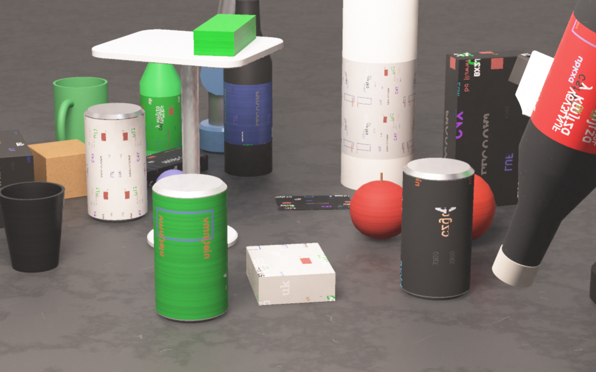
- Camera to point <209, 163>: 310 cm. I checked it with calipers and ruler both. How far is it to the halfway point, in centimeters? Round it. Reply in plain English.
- It works out to 155 cm.
